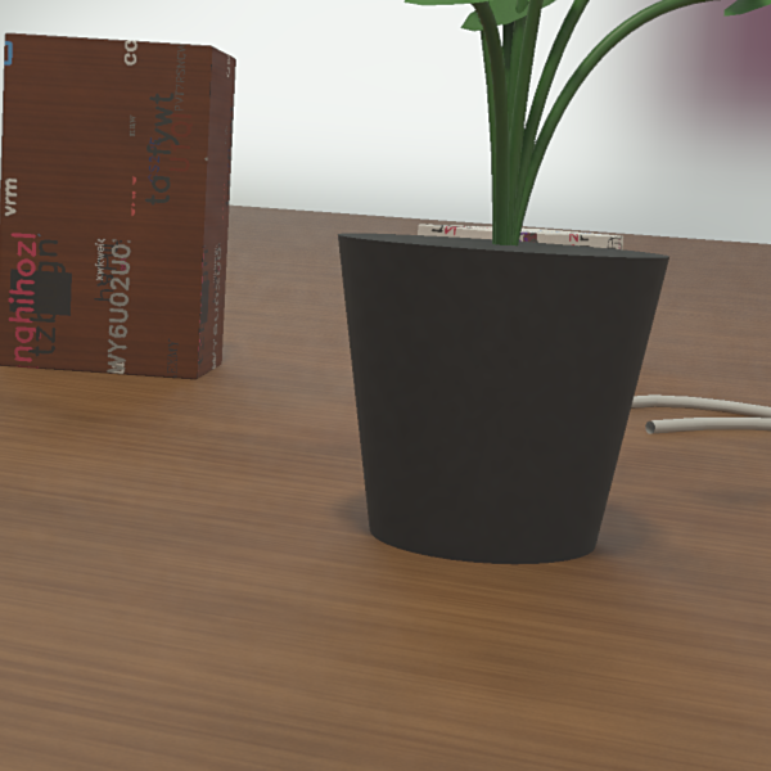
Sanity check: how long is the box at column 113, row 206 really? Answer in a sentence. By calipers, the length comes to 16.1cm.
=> It's 16.1cm long.
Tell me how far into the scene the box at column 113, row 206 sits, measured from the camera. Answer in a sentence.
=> That's 73.8cm.
